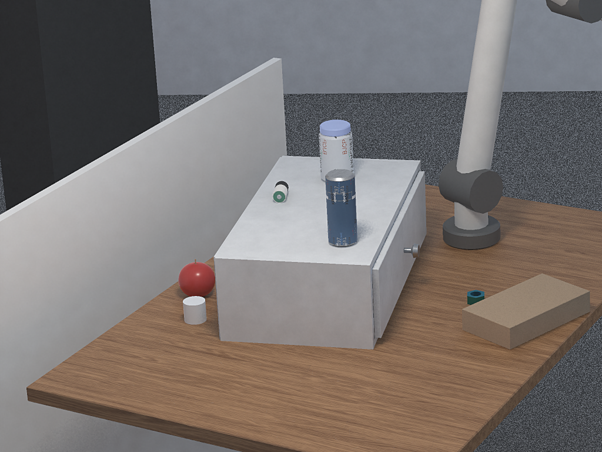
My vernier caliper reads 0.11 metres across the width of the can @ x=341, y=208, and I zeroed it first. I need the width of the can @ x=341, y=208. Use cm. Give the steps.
Real size = 11.0 cm (your figure)
No estimate is needed, so the answer is 11.0 cm.
